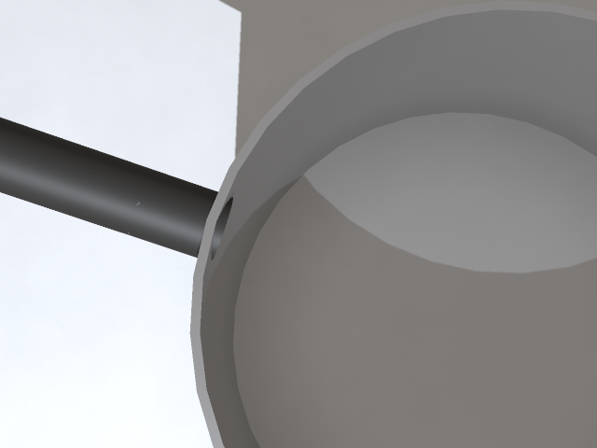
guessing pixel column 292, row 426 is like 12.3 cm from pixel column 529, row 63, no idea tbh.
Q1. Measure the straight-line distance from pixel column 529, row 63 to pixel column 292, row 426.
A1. 16.8 cm

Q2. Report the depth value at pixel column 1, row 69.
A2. 44.3 cm

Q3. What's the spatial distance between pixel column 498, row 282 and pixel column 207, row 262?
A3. 15.4 cm

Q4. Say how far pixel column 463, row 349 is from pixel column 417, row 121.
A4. 9.6 cm

